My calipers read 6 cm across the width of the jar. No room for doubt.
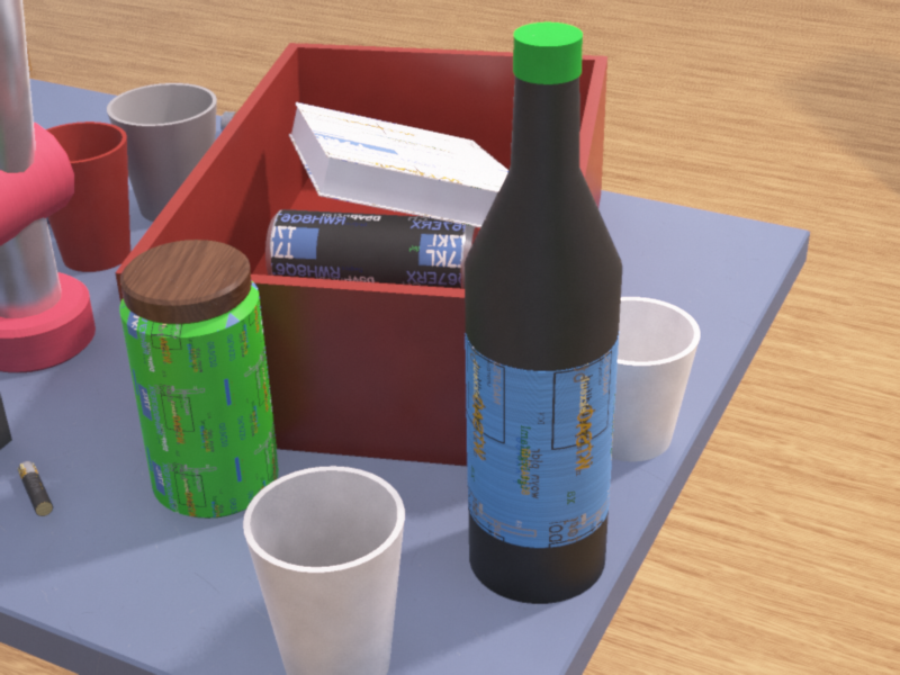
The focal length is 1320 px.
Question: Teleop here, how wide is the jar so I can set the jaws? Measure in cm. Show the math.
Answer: True size ≈ 6.0 cm (as stated)
Answer: 6.0 cm
